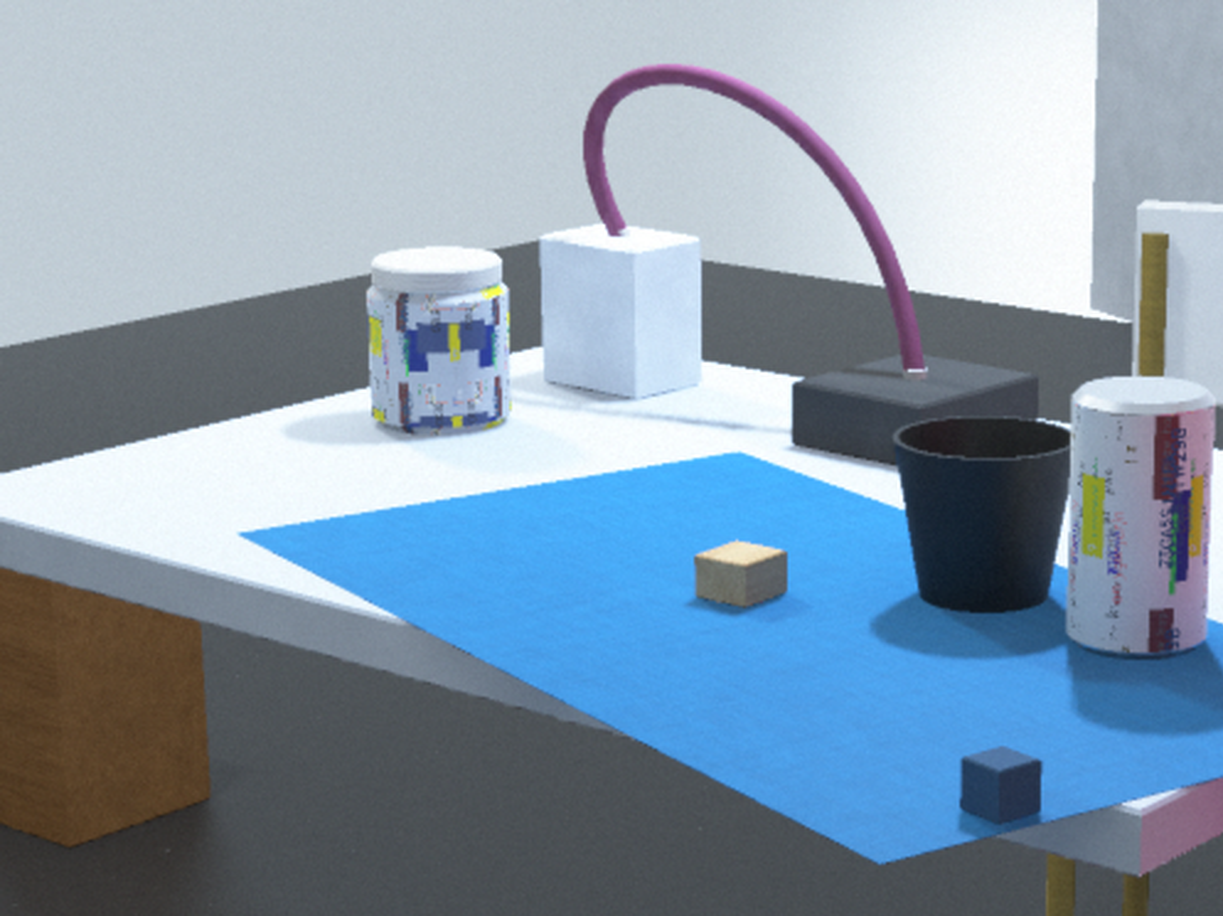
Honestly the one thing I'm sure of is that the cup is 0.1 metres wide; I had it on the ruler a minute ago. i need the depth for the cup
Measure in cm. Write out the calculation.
Actual size = 10.0 cm (from the question)
Opposite edges: (906, 514), (1064, 514)
Apparent size = 1064 − 906 = 158 px
Focal length ≈ 3150 px
Distance from the camera = focal length × actual size ÷ apparent size = 3150 × 10.0 ÷ 158 = 199.4 cm
